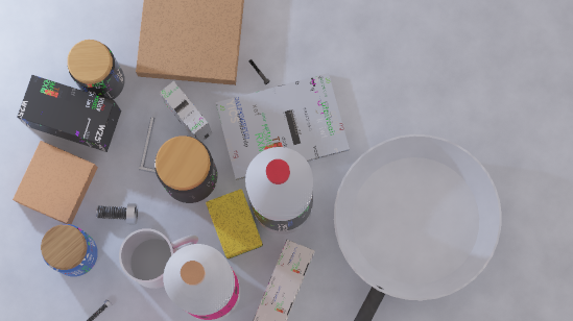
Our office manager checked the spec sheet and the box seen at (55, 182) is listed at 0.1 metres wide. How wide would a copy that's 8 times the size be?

It works out to 0.8 metres.

